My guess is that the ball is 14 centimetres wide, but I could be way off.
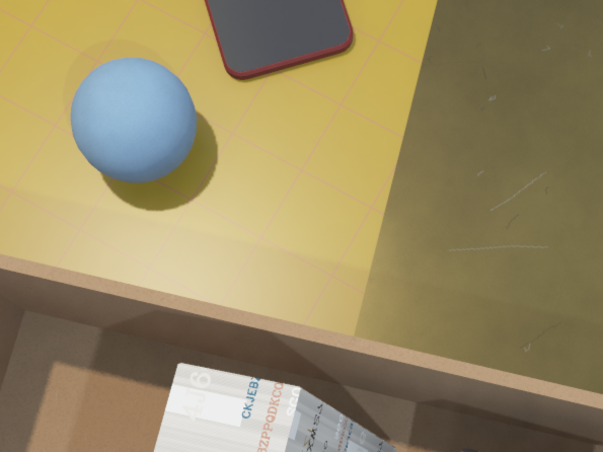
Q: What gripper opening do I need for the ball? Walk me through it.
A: Depth ≈ 54.1 cm
Opposite edges: (71, 120), (196, 120)
Size in the image = 196 − 71 = 125 px
Focal length ≈ 1030 px
Physical size = depth × size in the image / focal length = 54.1 × 125 / 1030 = 6.6 cm
